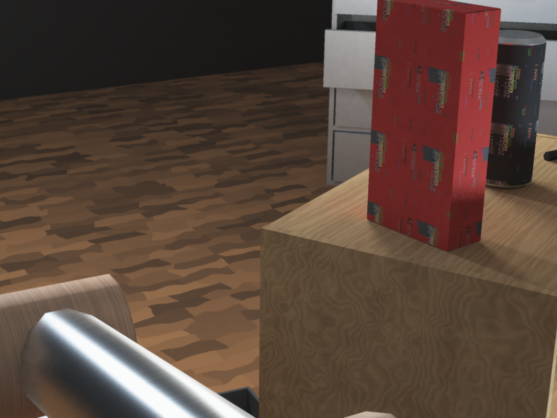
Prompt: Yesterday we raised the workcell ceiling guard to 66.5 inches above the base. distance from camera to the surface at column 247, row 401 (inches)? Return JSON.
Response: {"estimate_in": 61.7}

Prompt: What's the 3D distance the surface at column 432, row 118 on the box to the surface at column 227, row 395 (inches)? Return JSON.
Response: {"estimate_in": 35.9}

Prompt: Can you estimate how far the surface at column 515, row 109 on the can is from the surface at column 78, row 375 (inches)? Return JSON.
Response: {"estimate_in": 17.2}

